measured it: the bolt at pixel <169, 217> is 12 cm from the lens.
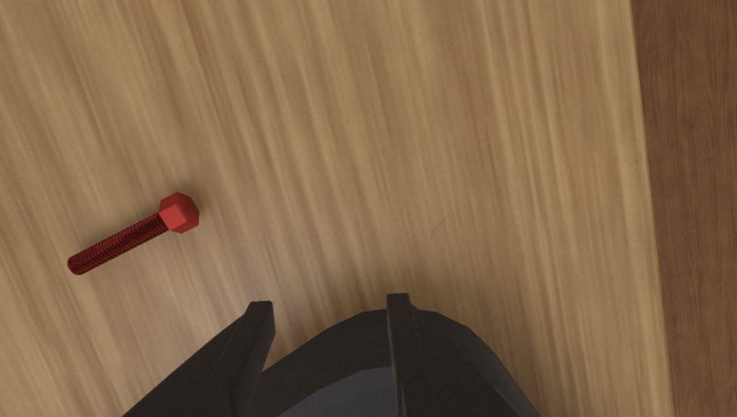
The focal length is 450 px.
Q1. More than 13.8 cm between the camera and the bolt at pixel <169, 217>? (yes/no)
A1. No

